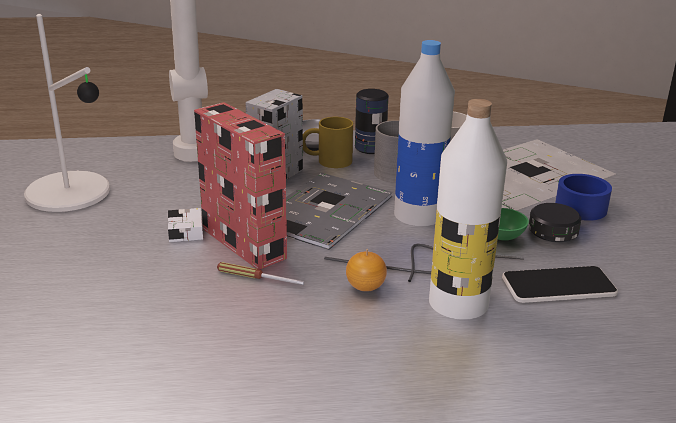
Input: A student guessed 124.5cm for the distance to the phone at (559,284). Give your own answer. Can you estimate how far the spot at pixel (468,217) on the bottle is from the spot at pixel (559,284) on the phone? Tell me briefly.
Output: Roughly 24.3cm.
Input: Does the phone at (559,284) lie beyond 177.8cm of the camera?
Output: no
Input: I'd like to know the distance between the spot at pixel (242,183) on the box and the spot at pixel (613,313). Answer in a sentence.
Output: That's roughly 57.9cm.
